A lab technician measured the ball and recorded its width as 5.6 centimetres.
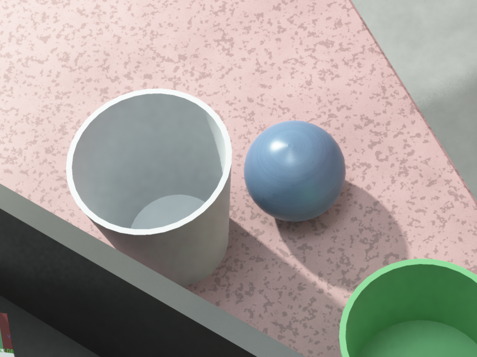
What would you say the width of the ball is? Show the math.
True span = 5.6 cm (as stated)
No estimate is needed, so the answer is 5.6 cm.
